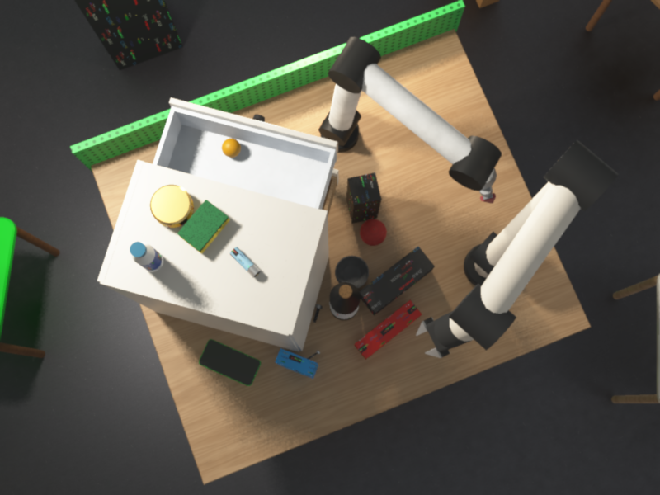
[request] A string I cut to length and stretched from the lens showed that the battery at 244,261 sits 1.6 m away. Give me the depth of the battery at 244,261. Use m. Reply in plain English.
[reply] The battery at 244,261 sits 1.6 m from the camera.
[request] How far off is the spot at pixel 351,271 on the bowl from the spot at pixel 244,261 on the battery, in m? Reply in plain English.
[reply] A straight line from the spot at pixel 244,261 on the battery to the spot at pixel 351,271 on the bowl would be 0.58 m long.
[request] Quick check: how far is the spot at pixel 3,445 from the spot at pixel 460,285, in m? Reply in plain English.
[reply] The Euclidean distance from the spot at pixel 3,445 to the spot at pixel 460,285 measures 1.75 m.
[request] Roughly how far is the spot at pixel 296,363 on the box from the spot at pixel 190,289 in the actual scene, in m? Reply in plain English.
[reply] Measured in 3D, the distance from the spot at pixel 296,363 on the box to the spot at pixel 190,289 is 0.42 m.
